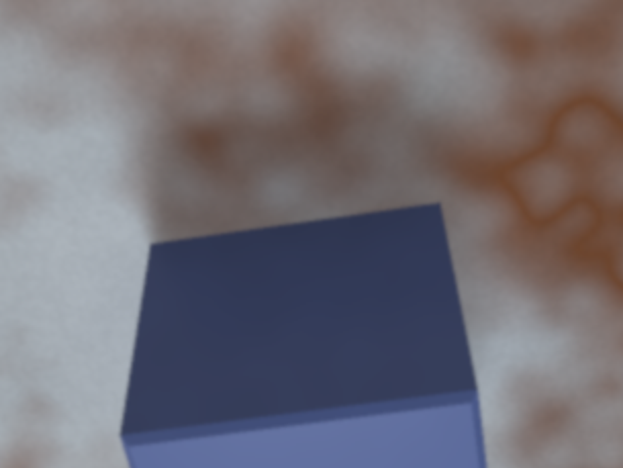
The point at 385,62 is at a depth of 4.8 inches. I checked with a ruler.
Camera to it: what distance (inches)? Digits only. 4.8
